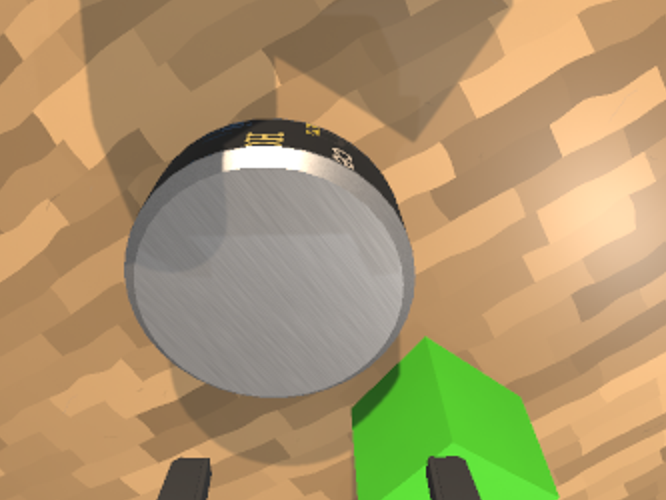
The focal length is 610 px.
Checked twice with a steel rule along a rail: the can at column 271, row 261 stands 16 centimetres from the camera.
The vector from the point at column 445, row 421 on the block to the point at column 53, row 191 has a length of 14.5 centimetres.
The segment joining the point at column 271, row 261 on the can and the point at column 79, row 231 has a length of 7.6 centimetres.
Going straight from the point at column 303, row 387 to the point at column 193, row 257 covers 5.4 centimetres.
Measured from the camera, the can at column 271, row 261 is 16 centimetres away.
